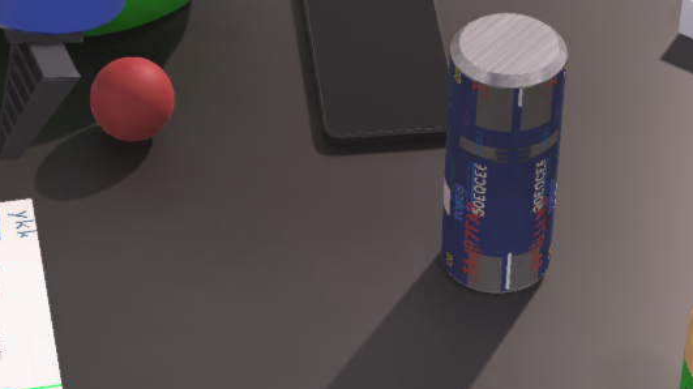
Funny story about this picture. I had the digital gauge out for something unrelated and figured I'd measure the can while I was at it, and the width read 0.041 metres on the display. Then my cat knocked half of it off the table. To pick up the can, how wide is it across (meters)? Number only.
0.041
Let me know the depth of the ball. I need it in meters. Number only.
1.013
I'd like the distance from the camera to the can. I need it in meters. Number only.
0.919
